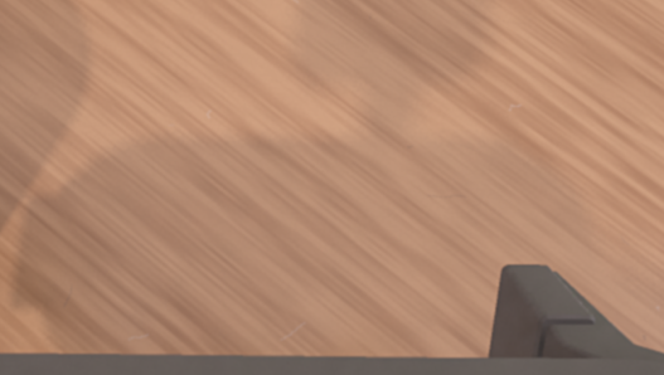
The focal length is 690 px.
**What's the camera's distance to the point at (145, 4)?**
214 millimetres

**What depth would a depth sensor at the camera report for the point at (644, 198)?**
220 millimetres

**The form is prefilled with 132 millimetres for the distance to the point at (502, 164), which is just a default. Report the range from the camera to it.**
216 millimetres

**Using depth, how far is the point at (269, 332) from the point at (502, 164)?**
87 millimetres

